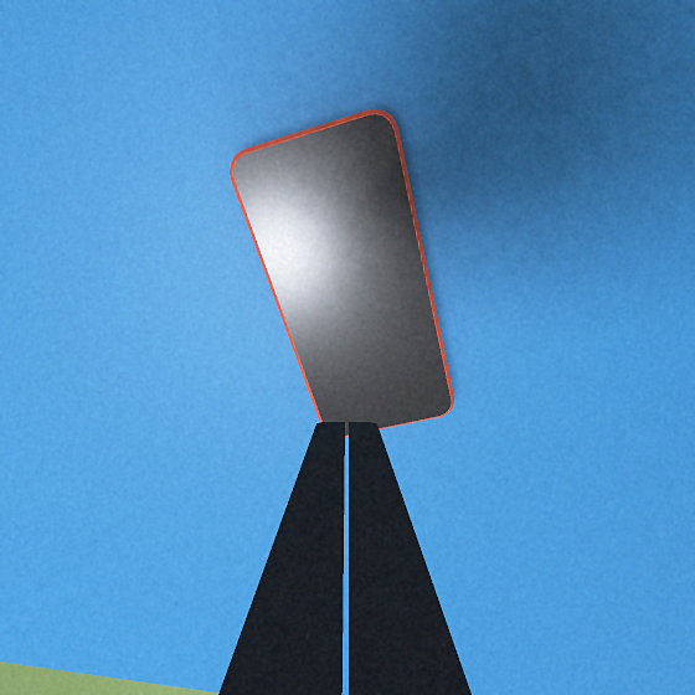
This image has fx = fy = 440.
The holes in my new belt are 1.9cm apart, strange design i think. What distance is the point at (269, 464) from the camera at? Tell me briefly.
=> 26.4cm or so.
